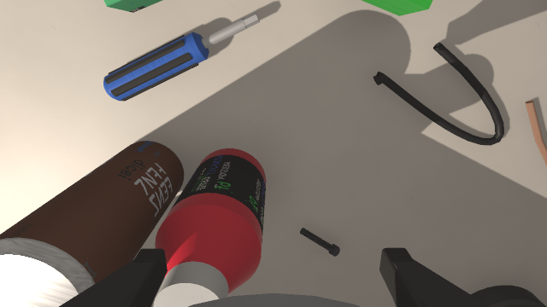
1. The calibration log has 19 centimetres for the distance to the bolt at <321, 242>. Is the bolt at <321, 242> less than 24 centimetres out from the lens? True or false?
true
